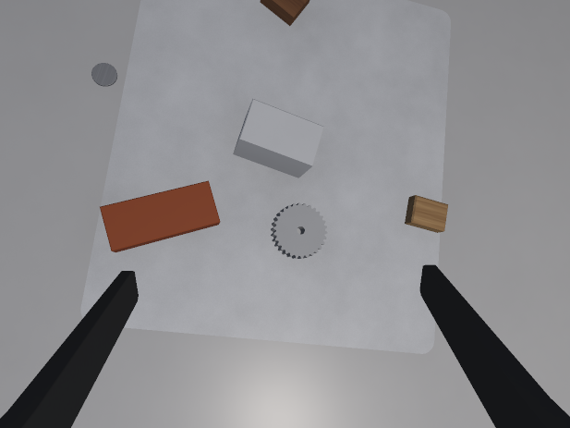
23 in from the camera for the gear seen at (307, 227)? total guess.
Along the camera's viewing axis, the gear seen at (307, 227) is 13 in out.
